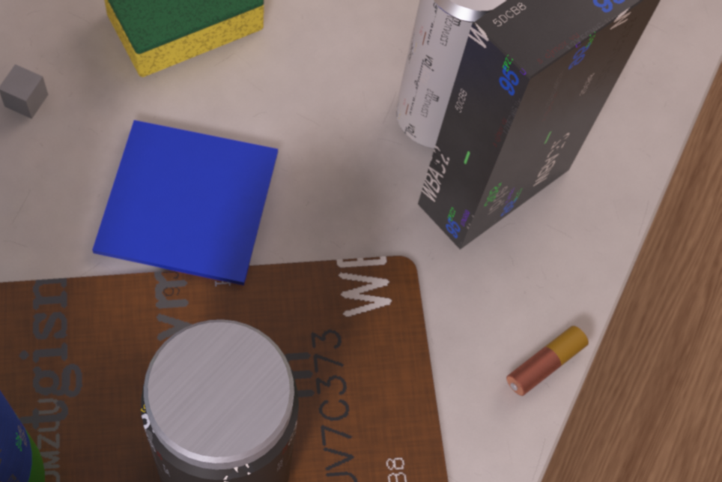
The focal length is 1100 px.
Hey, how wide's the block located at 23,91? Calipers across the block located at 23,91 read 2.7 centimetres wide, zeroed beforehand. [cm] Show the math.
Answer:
Real size = 2.7 cm (as stated)
There's nothing to calculate: the width is 2.7 cm.
